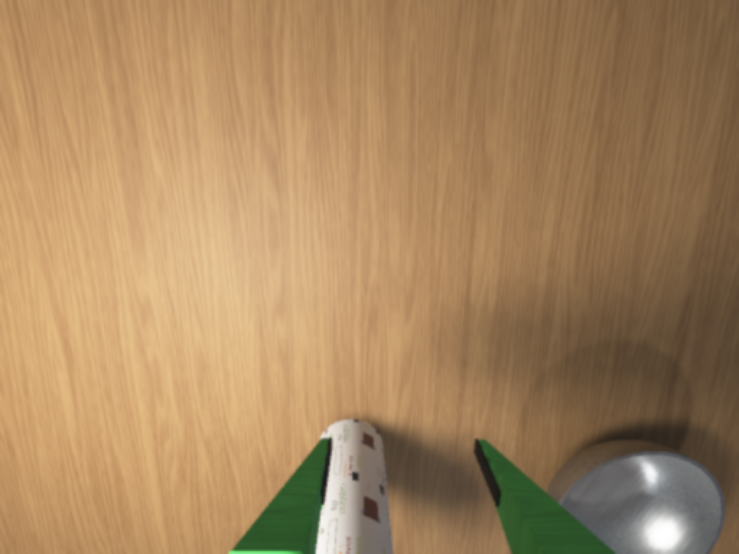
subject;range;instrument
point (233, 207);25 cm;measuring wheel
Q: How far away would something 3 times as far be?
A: 75 cm
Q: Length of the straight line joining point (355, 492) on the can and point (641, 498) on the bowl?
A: roughly 27.7 cm
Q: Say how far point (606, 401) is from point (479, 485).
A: roughly 13.1 cm
